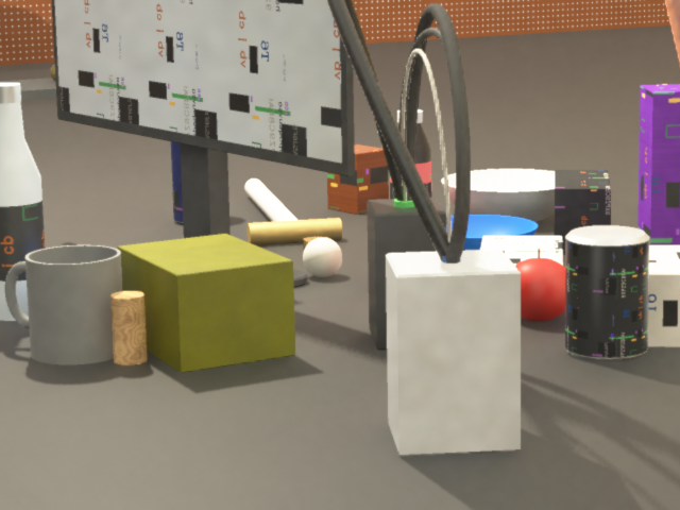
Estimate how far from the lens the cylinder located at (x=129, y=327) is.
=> about 5.2 ft
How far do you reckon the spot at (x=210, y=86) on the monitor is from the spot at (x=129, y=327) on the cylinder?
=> about 1.2 ft
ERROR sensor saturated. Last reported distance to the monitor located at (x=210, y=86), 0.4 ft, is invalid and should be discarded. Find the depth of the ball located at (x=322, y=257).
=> about 6.2 ft
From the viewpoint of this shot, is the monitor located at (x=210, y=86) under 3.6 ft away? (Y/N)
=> N
